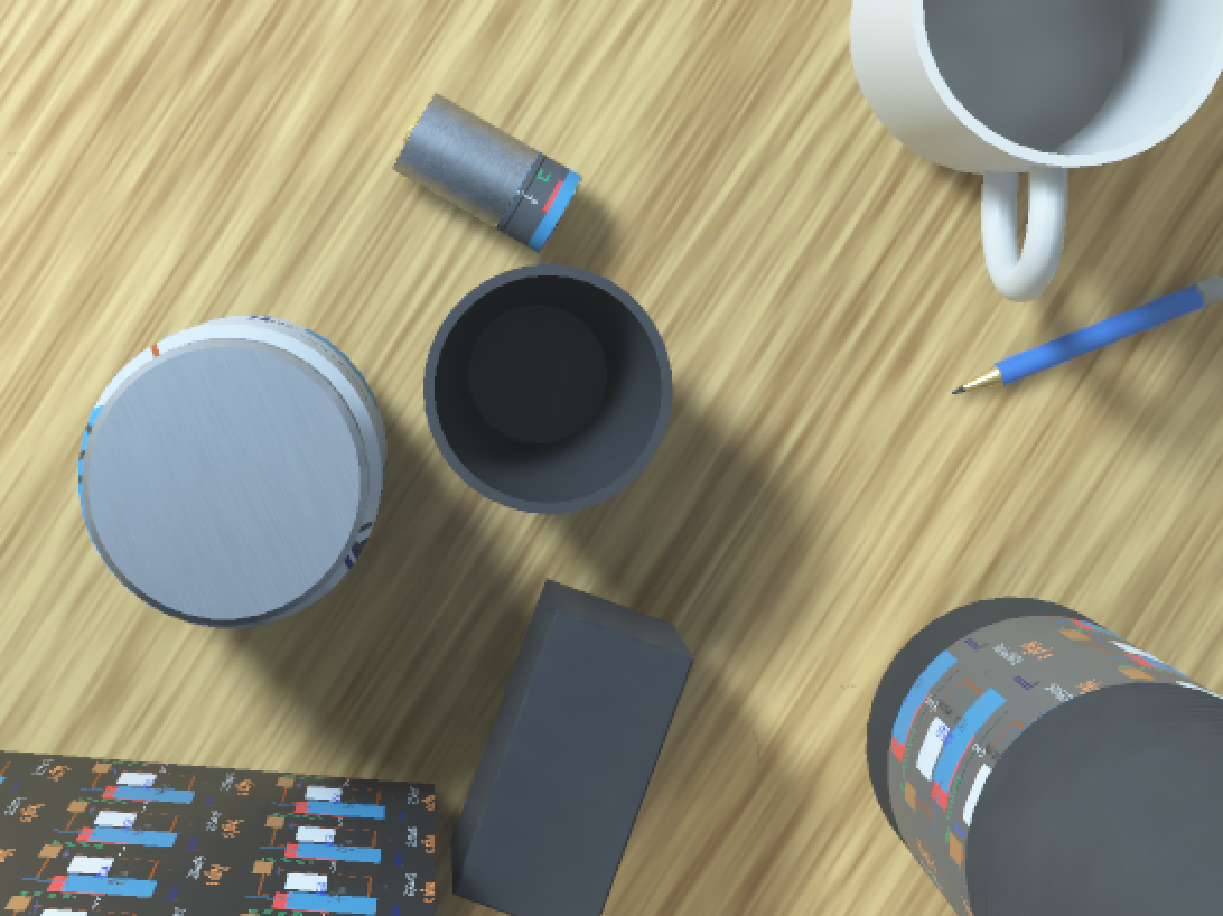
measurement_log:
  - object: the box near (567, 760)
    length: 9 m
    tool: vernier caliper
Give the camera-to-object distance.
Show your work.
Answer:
9 m can't be right, so I'll go by the picture.
Physical size: about 9.0 cm
Edge pixels: (512, 915), (624, 608)
Size in pixels = sqrt((624 - 512)^2 + (915 - 608)^2) = 327 px
Focal length: about 2770 px
Depth = focal length * physical size / size in pixels = 2770 * 9.0 / 327 = 76.2 cm
